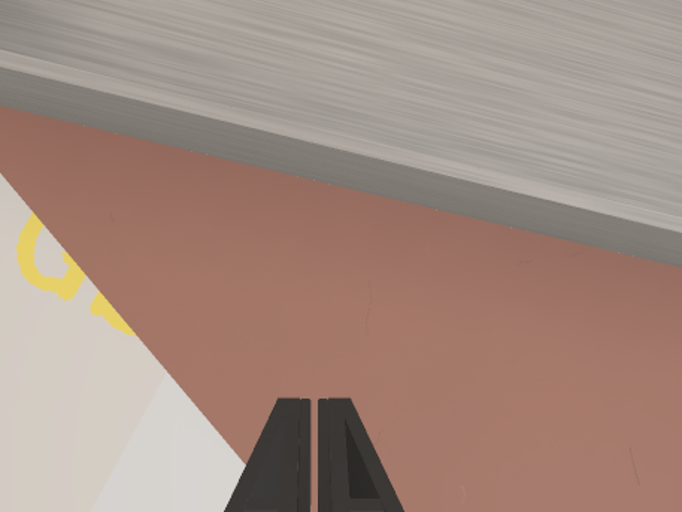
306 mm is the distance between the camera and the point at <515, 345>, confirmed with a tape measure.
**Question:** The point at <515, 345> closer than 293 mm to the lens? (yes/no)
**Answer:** no

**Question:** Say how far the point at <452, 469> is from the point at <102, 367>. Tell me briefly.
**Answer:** 126 mm

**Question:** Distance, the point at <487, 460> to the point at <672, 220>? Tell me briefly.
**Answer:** It comes to 111 mm.

